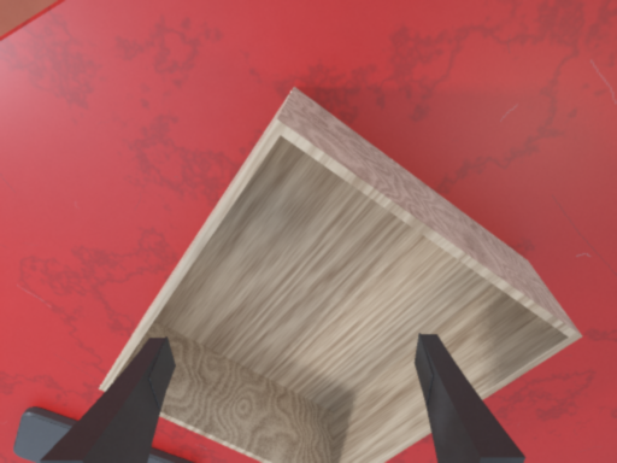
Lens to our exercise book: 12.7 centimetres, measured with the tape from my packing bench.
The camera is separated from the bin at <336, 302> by 23.5 centimetres.
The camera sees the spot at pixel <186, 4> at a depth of 16.3 centimetres.
